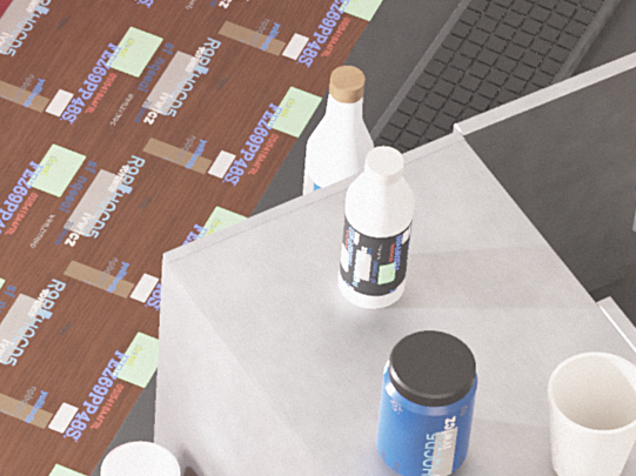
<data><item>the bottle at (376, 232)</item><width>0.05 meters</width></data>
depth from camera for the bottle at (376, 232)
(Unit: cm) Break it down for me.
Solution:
Physical span ≈ 5.0 cm (your figure)
Endpoints: (343, 223), (410, 230)
Span in pixels = √((410 − 343)² + (230 − 223)²) = 67 px
Focal length ≈ 4320 px
Depth = focal length × physical span ÷ span in pixels = 4320 × 5.0 ÷ 67 = 322.4 cm
